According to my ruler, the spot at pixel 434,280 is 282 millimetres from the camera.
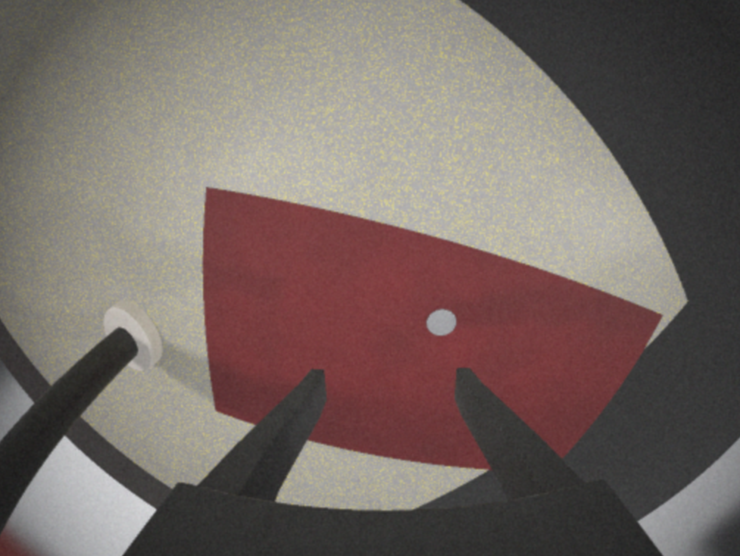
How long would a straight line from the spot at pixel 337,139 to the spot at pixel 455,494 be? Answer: I get 2306 millimetres.
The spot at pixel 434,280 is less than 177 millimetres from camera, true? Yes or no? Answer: no
